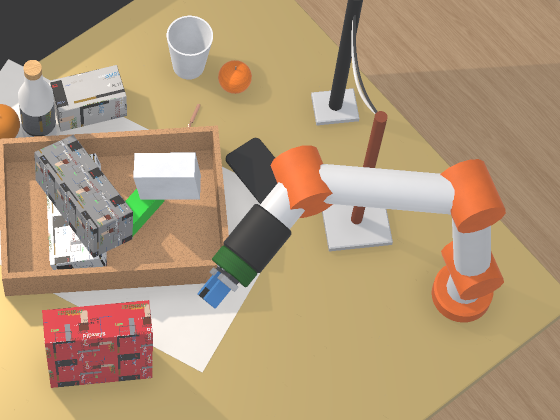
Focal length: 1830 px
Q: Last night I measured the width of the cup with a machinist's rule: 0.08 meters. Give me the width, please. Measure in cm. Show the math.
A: Physical size = 8.0 cm (as stated)
Answer: 8.0 cm
